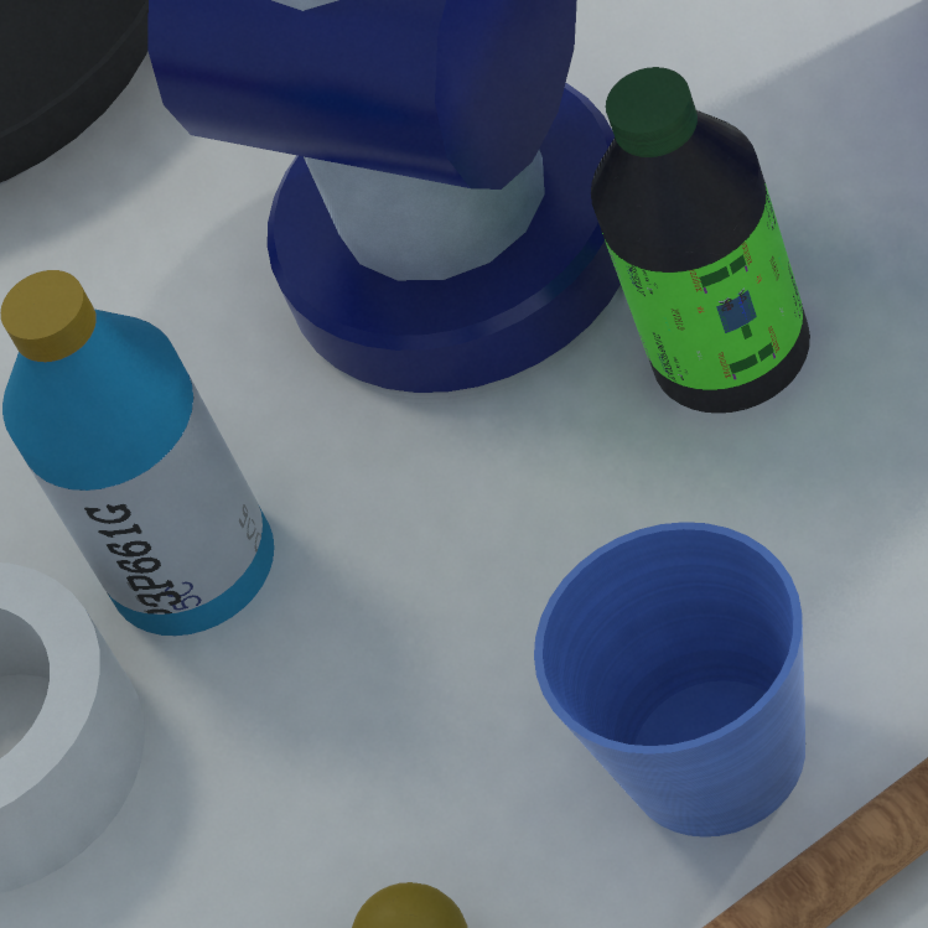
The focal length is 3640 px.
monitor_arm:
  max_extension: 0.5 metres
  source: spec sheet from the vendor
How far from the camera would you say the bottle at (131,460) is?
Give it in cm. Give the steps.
Actual size ≈ 6.4 cm
Edges: (48, 496), (202, 402)
Size in pixels = √((202 - 48)² + (496 - 402)²) = 180 px
Depth = focal length × actual size / size in pixels = 3640 × 6.4 / 180 = 129.4 cm
